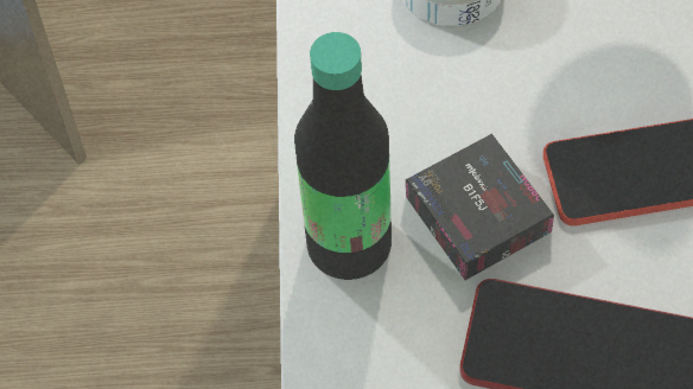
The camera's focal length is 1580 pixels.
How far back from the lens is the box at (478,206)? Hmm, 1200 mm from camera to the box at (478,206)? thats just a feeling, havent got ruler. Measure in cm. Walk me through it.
True span ≈ 7.6 cm
Endpoints: (435, 236), (522, 174)
Span in pixels = √((522 - 435)² + (236 - 174)²) = 107 px
Depth = focal length · true span / span in pixels = 1580 · 7.6 / 107 = 112.2 cm
